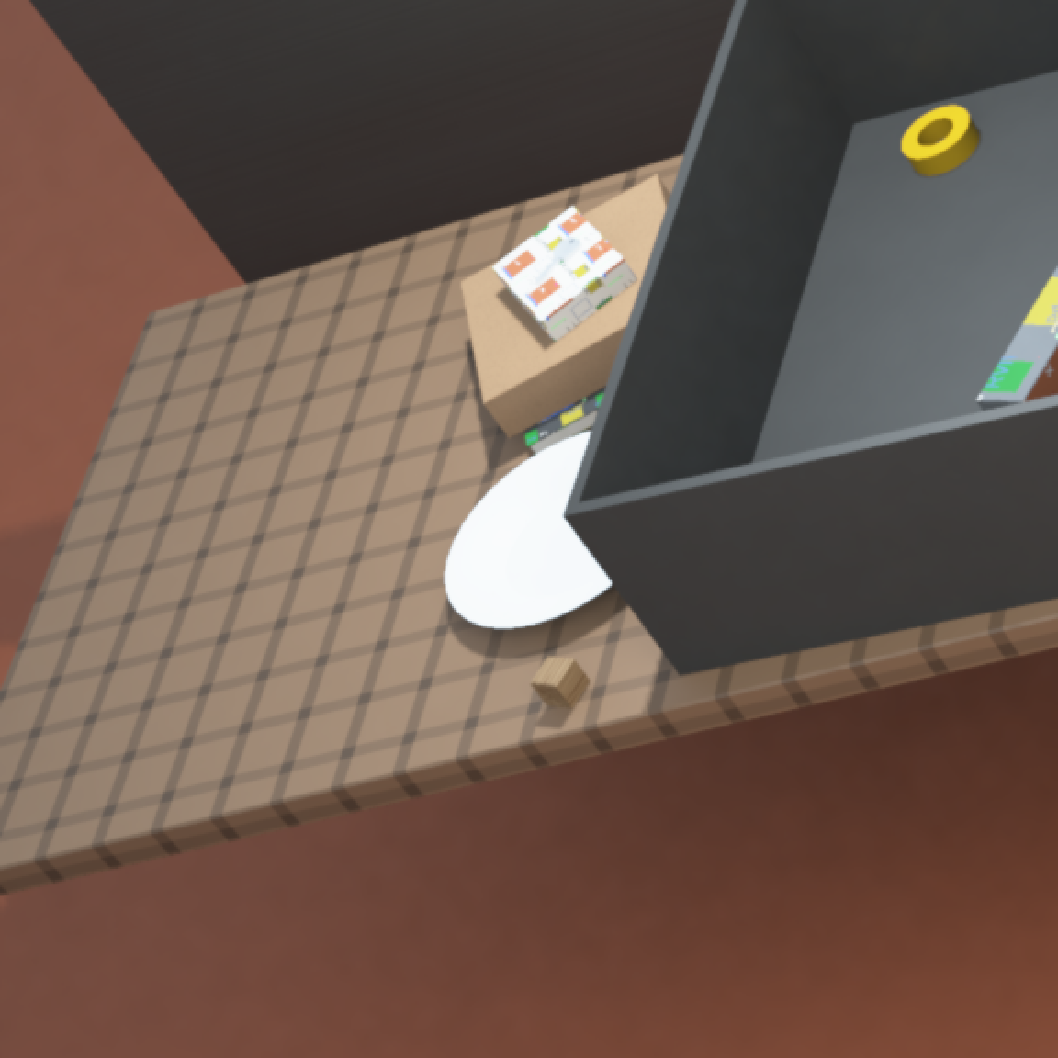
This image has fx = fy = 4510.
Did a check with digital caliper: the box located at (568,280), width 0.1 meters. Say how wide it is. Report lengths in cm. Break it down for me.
Actual span ≈ 10.0 cm, as given
No estimate is needed, so the answer is 10.0 cm.
